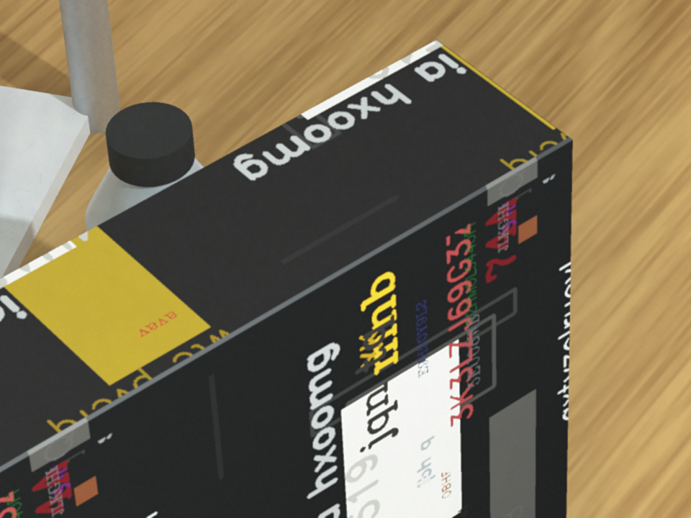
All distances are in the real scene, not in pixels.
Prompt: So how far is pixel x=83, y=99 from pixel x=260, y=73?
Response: roughly 80 mm

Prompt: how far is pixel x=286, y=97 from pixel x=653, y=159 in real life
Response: Straight line: 154 mm.

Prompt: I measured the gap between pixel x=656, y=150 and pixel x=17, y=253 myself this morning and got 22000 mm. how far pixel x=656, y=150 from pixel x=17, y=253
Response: I think there's been a mix-up: it looks like 259 mm, not 22000 mm.

